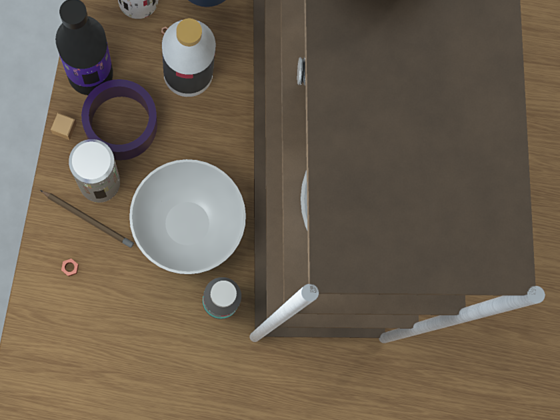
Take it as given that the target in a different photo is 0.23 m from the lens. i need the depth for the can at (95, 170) roughly 1.2 m
